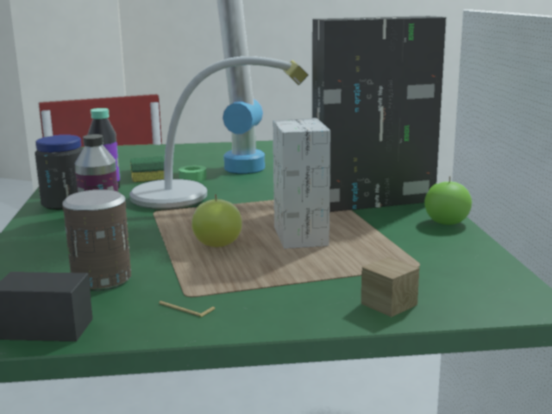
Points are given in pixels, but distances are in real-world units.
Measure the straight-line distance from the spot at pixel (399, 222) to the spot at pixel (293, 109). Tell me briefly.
My estimate is 108.2 inches.

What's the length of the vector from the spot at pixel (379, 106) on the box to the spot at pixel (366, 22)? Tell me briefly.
I'd say 5.2 inches.

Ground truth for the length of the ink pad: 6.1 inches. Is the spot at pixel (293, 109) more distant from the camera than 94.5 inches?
yes

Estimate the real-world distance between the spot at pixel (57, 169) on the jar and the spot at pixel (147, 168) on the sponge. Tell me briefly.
roughly 8.8 inches

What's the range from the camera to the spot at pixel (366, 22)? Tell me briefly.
It's 41.4 inches away.

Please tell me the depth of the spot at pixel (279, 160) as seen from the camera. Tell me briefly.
The spot at pixel (279, 160) sits about 37.8 inches away.

